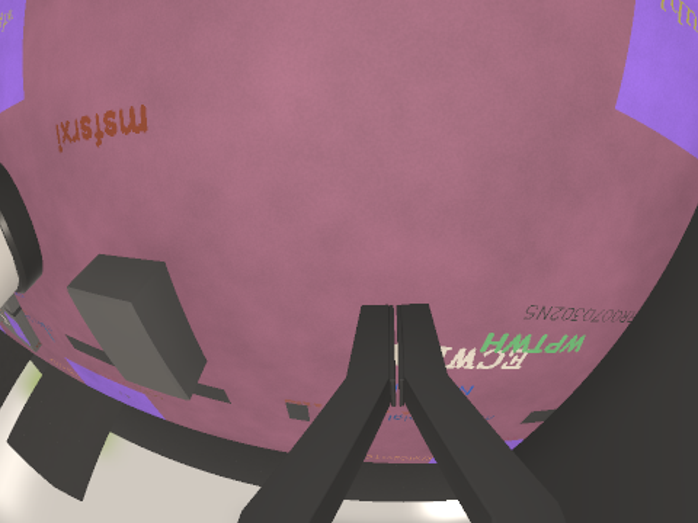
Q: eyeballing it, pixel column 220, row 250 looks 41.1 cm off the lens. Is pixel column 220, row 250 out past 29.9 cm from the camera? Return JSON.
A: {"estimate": false}
